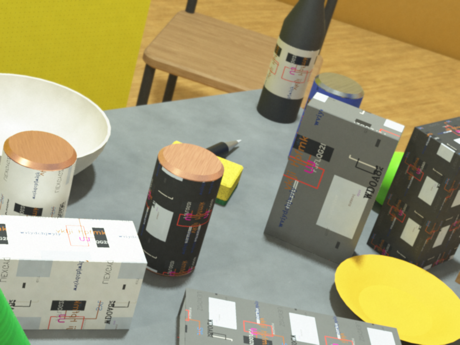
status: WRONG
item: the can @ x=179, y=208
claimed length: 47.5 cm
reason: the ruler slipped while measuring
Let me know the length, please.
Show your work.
Depth ≈ 88.2 cm
Endpoints: (157, 274), (196, 145)
Apparent span = √((196 - 157)² + (274 - 145)²) = 135 px
Focal length ≈ 890 px
Physical span = depth · apparent span / focal length = 88.2 · 135 / 890 = 13.4 cm
